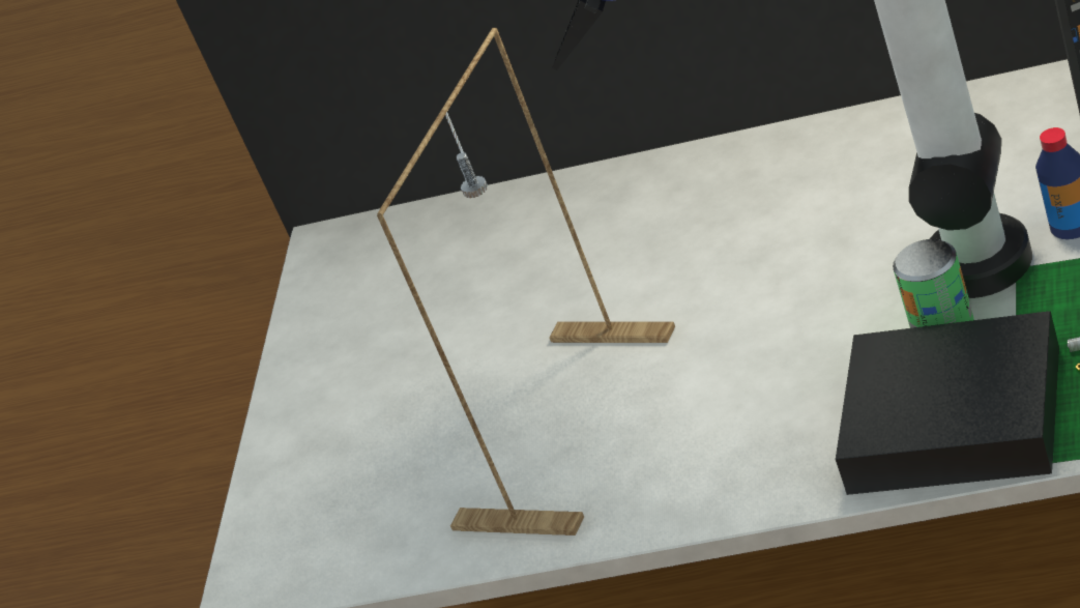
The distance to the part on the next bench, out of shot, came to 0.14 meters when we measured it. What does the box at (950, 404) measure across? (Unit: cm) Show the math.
Distance from the camera ≈ 280.2 cm
Endpoints: (842, 413), (1056, 391)
Size in the image = sqrt((1056 - 842)^2 + (413 - 391)^2) = 215 px
Focal length ≈ 2550 px
Real size = distance from the camera * size in the image / focal length = 280.2 * 215 / 2550 = 23.6 cm
